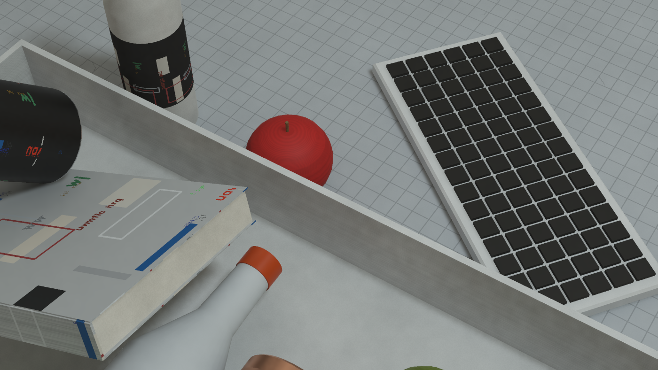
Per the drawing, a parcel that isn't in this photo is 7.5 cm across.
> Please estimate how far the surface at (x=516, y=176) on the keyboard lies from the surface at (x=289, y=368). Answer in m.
0.288
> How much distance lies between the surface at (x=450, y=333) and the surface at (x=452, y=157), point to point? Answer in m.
0.163
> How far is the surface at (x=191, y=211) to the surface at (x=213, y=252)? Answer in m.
0.033
